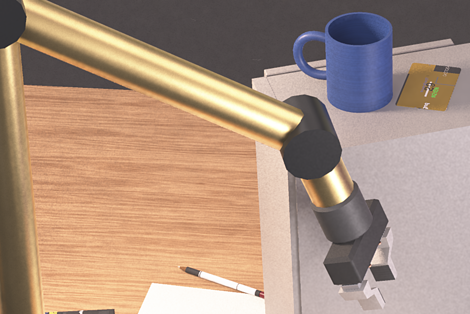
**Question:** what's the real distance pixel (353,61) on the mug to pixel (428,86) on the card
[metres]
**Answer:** approximately 0.11 m

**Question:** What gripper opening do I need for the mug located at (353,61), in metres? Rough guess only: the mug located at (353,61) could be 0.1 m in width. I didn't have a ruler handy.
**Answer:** approximately 0.11 m

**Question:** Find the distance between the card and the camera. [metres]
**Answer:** approximately 2.08 m

